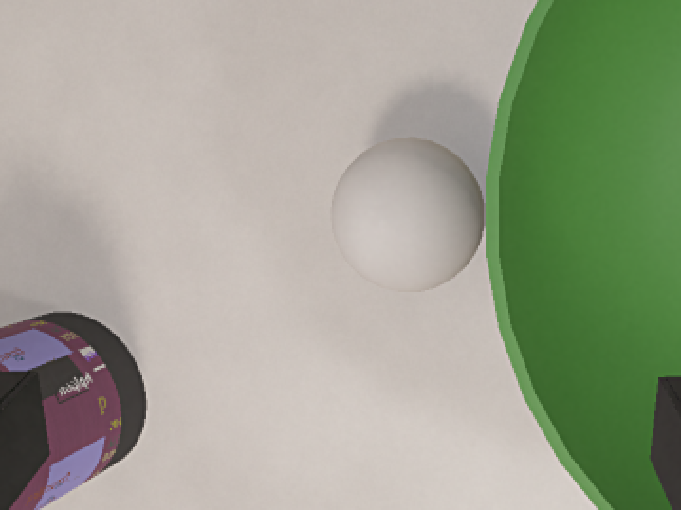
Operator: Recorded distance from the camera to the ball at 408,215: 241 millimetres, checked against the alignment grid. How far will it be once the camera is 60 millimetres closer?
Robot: That would be 181 millimetres.
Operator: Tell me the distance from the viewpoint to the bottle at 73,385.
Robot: It's 299 millimetres away.
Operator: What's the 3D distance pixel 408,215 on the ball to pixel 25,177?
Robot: I get 155 millimetres.
